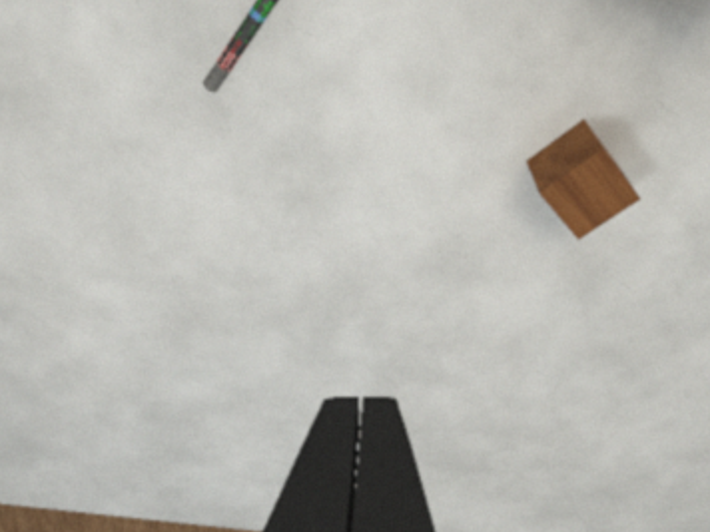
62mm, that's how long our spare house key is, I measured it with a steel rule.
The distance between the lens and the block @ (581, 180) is 315mm.
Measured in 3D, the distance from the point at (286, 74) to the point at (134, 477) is 347mm.
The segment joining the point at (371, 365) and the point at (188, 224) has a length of 153mm.
